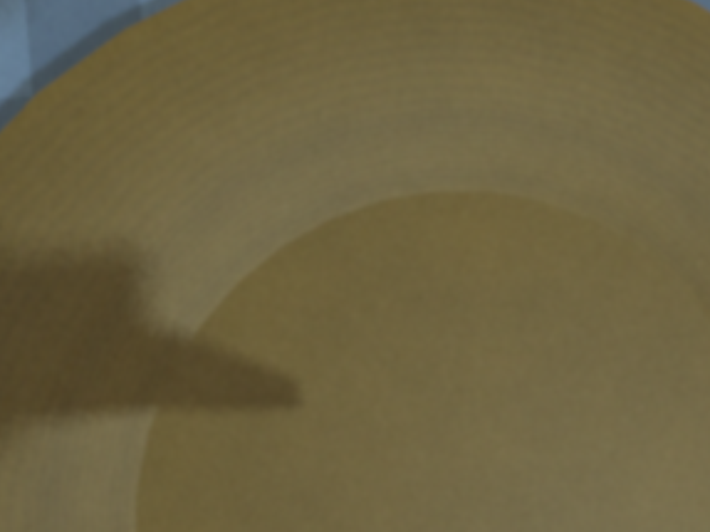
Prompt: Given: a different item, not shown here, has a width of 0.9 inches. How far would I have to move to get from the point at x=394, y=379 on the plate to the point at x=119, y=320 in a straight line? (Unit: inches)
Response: ~2 inches

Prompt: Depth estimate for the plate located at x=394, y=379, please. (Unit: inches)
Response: ~6.5 inches

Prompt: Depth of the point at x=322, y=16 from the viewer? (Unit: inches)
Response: ~6.3 inches

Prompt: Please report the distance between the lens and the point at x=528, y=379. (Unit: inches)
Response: ~6.5 inches

